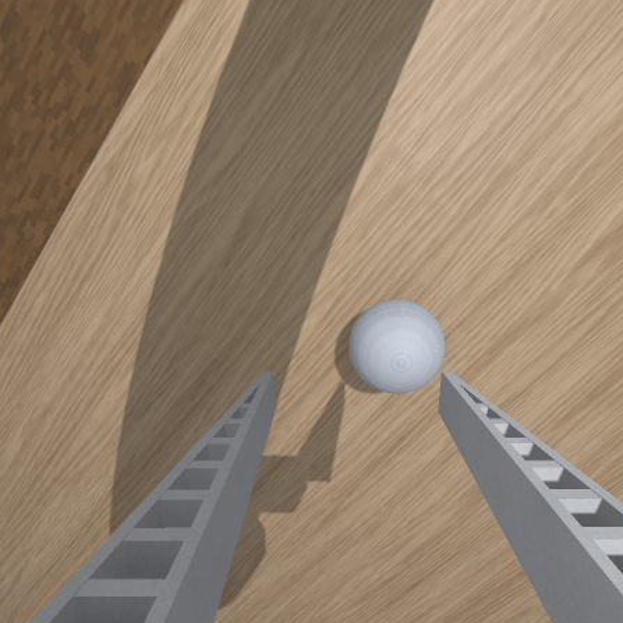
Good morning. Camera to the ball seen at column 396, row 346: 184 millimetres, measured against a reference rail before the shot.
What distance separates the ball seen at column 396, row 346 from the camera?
184 millimetres
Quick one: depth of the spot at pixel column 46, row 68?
895 millimetres
